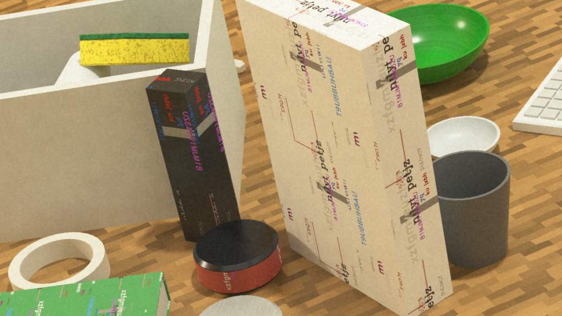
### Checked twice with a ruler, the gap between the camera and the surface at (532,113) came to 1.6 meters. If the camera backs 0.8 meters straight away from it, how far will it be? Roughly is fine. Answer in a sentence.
Going by the figure you gave, it's 2.4 meters.

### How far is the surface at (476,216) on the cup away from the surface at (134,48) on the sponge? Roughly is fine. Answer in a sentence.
I get 0.4 meters.

